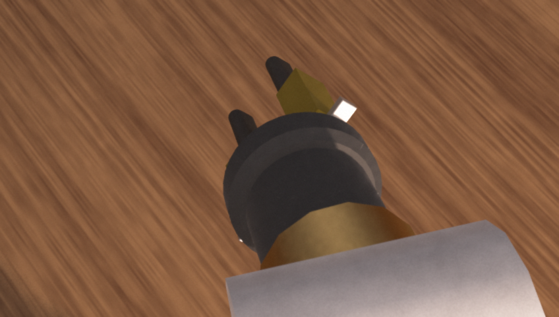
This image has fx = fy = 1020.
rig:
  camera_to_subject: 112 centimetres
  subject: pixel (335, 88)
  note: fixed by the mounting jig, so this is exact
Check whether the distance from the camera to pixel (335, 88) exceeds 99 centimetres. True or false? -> true
